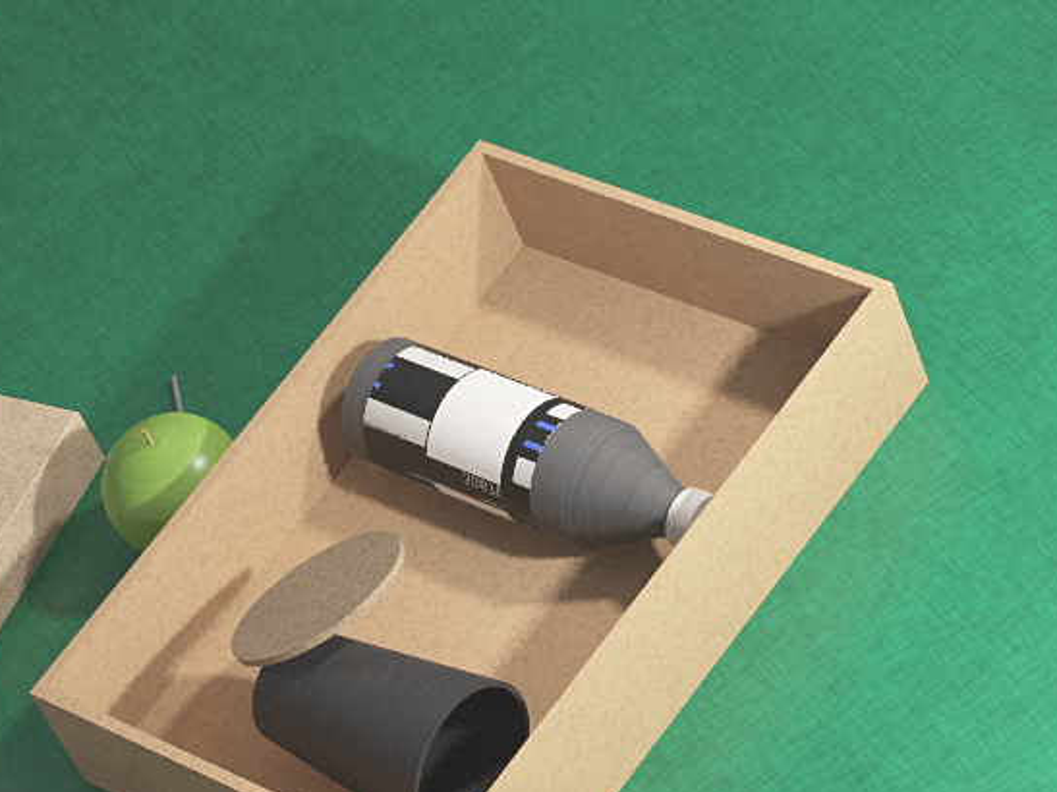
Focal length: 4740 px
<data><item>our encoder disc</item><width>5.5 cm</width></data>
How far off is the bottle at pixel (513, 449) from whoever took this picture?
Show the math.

Actual size: about 6.4 cm
Endpoints: (502, 514), (549, 392)
Size in pixels = sqrt((549 - 502)^2 + (514 - 392)^2) = 131 px
Depth = focal length * actual size / size in pixels = 4740 * 6.4 / 131 = 231.6 cm
